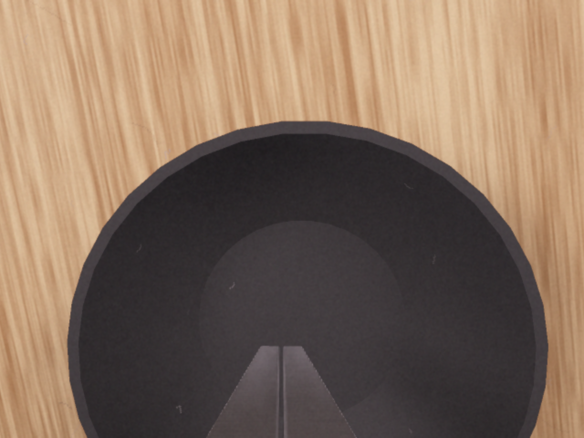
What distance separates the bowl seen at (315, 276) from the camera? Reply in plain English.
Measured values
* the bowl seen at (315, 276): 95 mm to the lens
It's 95 mm away.
